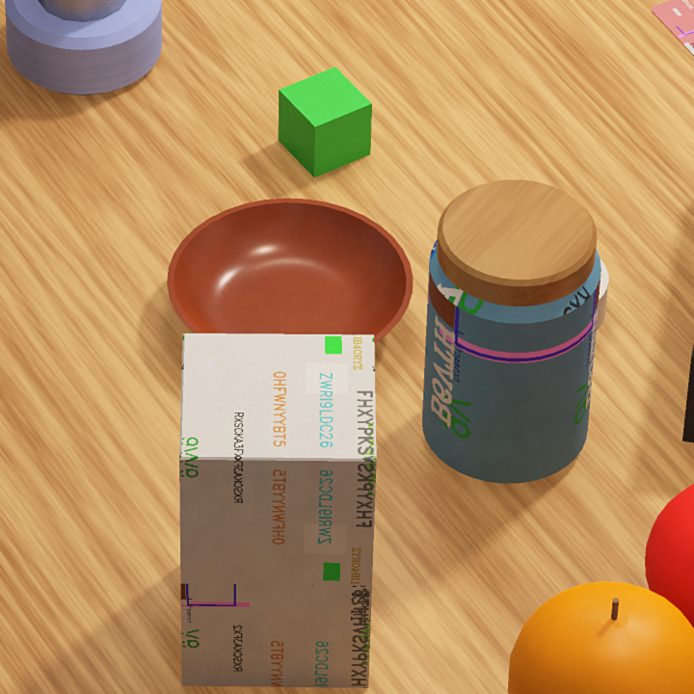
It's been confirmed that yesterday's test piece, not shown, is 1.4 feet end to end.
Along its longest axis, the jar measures 0.4 feet.
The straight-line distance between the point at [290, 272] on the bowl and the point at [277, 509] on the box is 0.9 feet.
